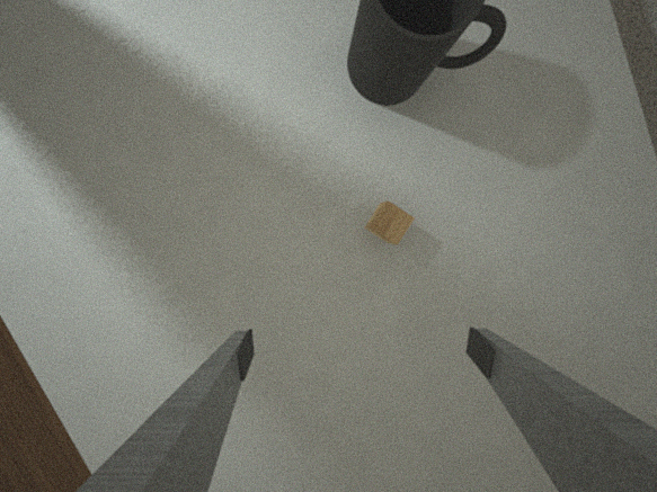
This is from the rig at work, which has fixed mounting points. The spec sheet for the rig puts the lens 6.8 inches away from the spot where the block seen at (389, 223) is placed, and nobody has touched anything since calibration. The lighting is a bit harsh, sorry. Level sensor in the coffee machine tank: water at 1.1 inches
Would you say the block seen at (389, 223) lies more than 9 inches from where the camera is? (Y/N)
N

